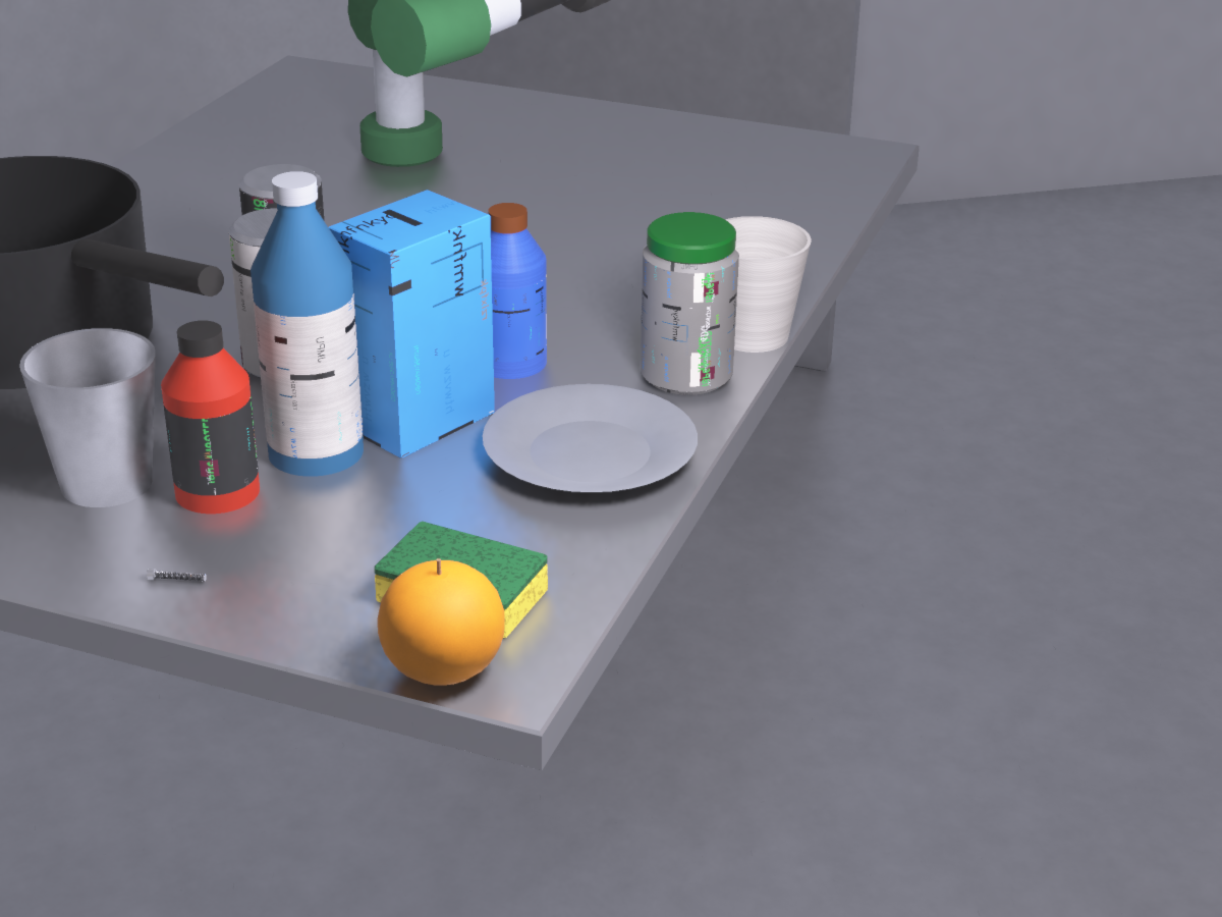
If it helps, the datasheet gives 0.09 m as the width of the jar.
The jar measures 0.09 m across.
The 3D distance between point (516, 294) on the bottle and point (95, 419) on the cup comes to 0.43 m.
